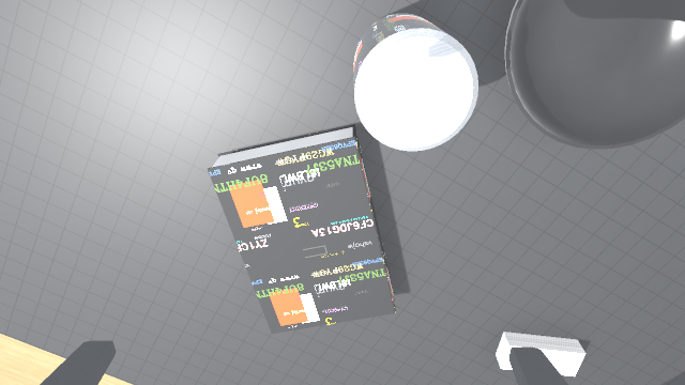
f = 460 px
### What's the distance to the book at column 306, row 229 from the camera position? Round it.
approx. 40 cm

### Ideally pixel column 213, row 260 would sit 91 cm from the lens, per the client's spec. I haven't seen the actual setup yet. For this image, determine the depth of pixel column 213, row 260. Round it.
approx. 46 cm

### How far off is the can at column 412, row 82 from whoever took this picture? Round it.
approx. 27 cm

